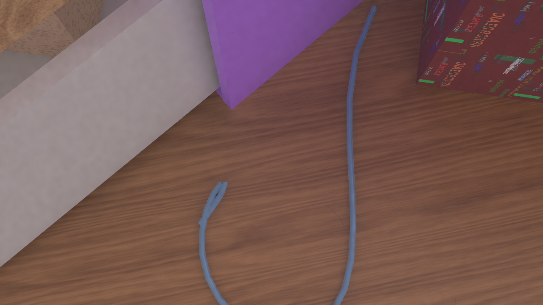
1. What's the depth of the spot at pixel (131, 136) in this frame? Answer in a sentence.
The distance between the lens and the spot at pixel (131, 136) is 32.8 cm.
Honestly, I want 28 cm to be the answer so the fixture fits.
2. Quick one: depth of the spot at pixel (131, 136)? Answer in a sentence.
The spot at pixel (131, 136) sits 32.8 cm from the camera.
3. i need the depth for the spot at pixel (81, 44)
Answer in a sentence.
The spot at pixel (81, 44) sits 23.7 cm from the camera.
